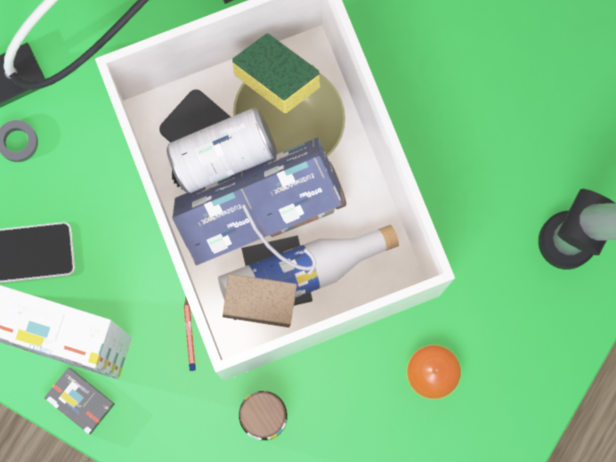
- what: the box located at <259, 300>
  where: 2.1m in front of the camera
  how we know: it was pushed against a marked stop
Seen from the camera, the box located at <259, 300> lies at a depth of 2.1m.
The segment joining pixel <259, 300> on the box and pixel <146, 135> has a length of 0.3m.
